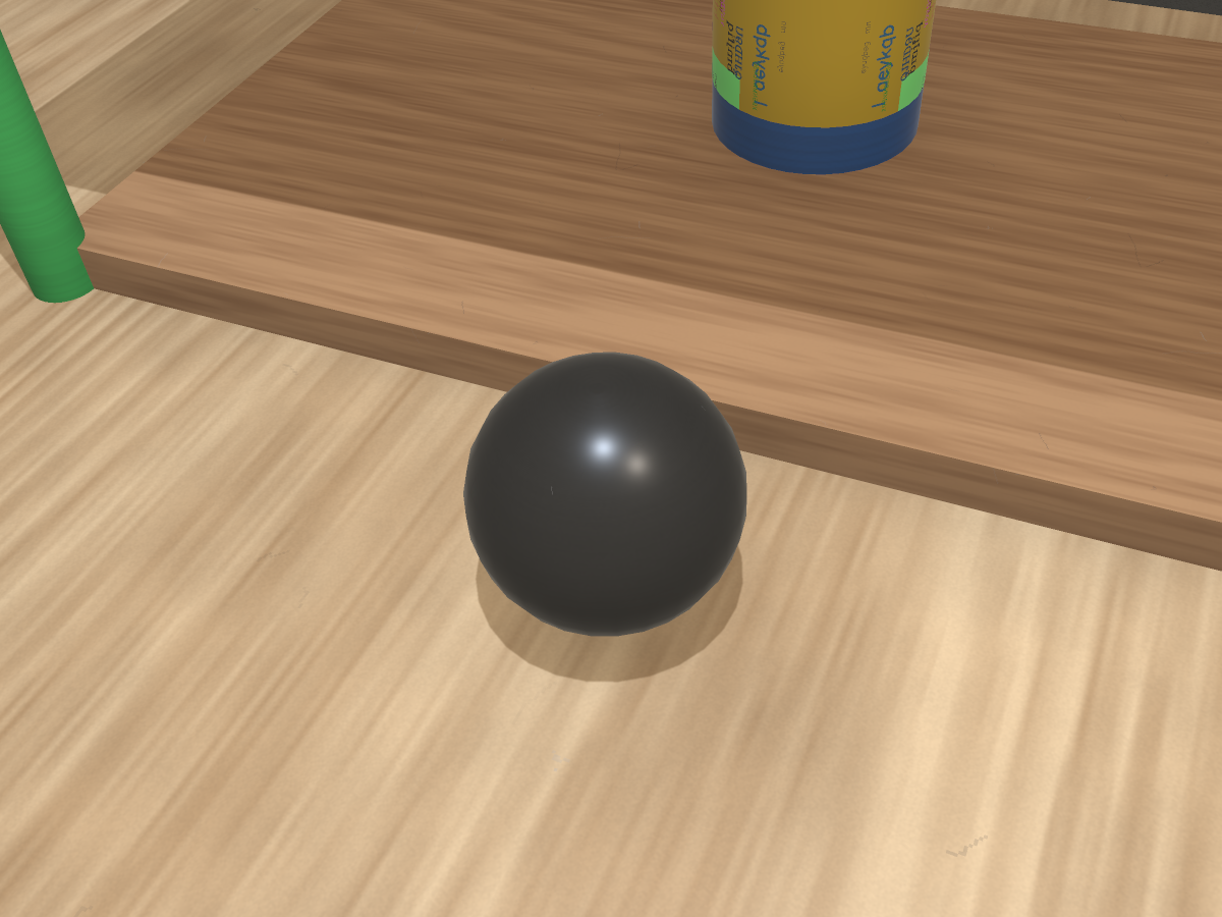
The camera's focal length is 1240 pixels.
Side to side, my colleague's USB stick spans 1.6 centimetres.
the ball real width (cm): 5
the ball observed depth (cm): 22
